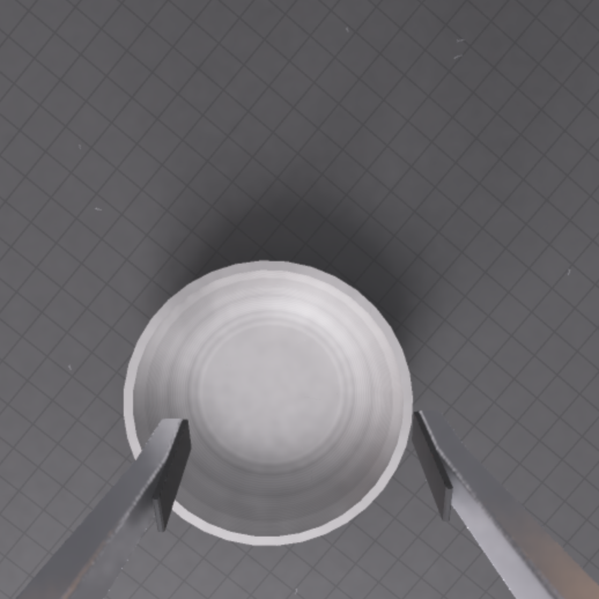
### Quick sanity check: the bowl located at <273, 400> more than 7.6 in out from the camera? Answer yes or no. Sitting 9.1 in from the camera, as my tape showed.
yes

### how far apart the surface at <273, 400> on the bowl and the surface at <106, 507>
about 3.8 in

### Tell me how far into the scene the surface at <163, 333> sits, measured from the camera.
about 8.4 in

